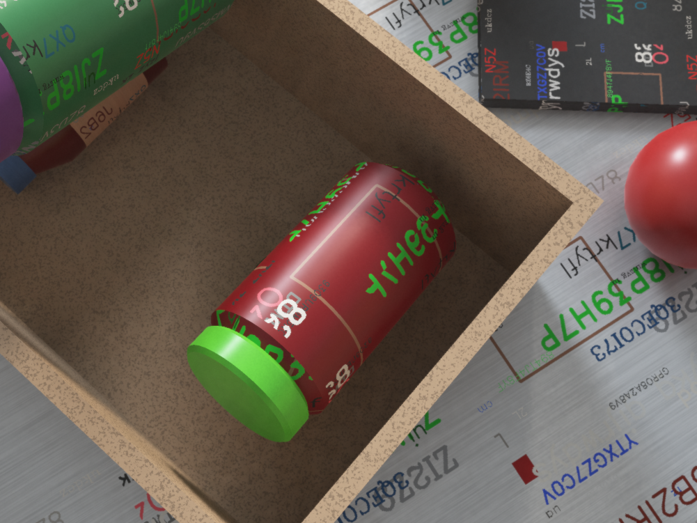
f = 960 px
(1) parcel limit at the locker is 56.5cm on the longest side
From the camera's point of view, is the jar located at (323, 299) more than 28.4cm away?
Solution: Yes.
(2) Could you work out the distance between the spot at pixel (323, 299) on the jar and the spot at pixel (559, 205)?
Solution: Approximately 10.3cm.
